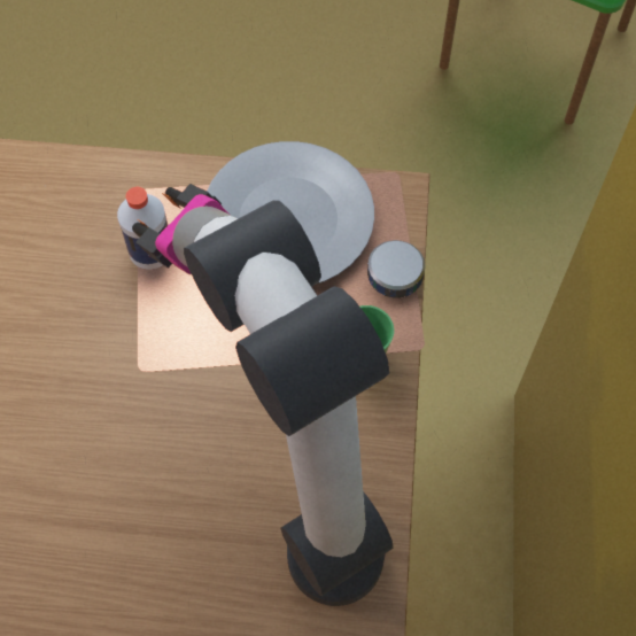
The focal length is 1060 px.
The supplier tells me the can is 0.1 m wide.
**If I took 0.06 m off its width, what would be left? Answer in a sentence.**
That would be 0.04 m.

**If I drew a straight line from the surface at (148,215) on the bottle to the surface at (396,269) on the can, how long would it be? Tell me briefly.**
Straight line: 0.44 m.

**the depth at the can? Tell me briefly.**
Depth: 1.88 m.

